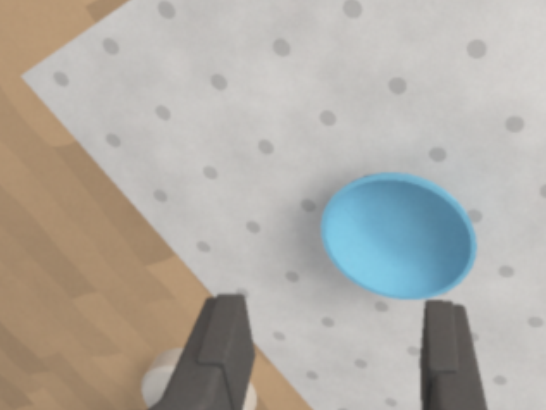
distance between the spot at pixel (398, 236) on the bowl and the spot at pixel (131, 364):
0.28m
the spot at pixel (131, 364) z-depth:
0.525m
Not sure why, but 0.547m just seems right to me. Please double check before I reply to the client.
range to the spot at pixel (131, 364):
0.525m
